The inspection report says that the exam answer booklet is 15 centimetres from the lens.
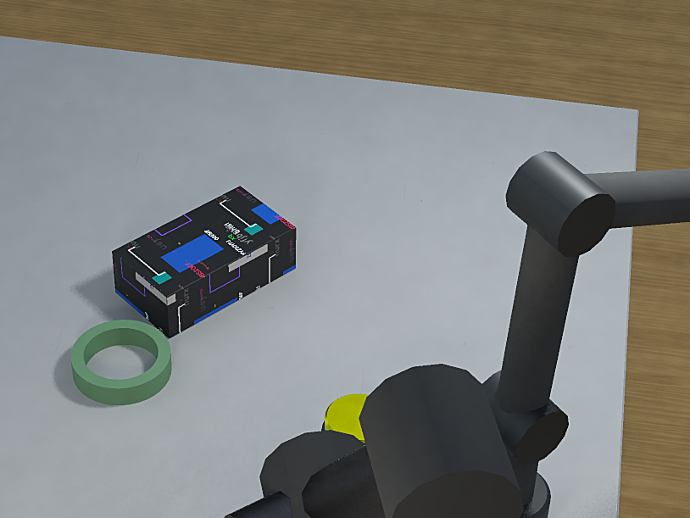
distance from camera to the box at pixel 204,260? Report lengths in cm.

173.8

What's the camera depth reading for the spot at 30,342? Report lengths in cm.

172.4

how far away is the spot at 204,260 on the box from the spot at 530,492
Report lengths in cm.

44.3

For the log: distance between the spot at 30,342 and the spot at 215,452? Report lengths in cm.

25.2

